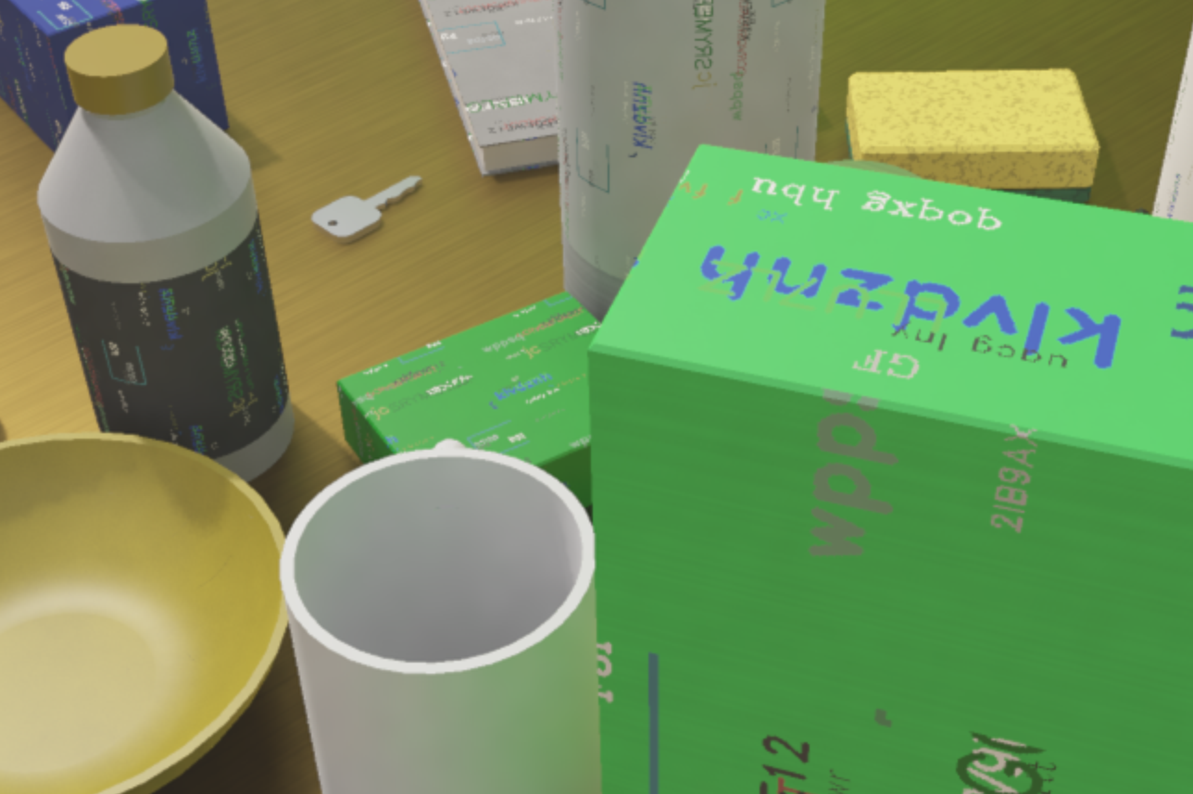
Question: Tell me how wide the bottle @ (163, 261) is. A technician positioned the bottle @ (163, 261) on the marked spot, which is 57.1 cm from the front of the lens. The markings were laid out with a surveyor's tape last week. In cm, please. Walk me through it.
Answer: Depth ~ 57.1 cm, as given
Endpoints: (57, 276), (261, 239)
Apparent span = sqrt((261 - 57)**2 + (276 - 239)**2) = 207 px
Focal length ~ 1840 px
Real span = depth * apparent span / focal length = 57.1 * 207 / 1840 = 6.4 cm
